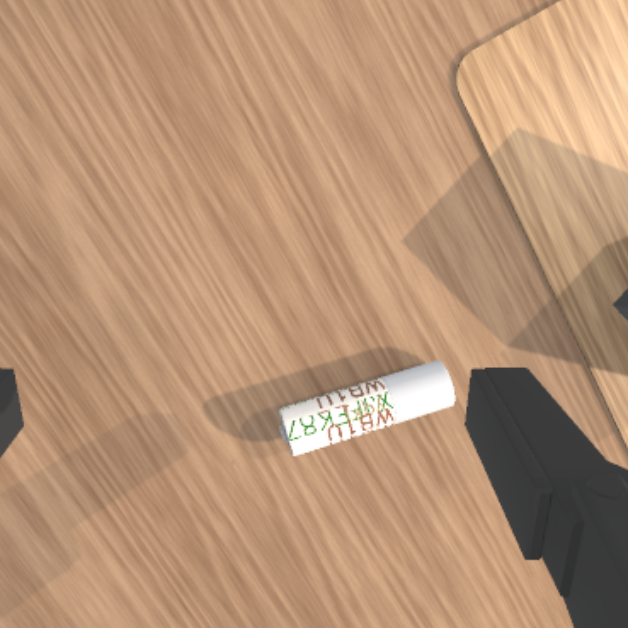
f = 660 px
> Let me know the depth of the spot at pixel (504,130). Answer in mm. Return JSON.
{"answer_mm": 195}
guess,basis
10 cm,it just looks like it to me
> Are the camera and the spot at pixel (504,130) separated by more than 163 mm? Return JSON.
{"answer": true}
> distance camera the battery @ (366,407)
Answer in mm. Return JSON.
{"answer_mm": 186}
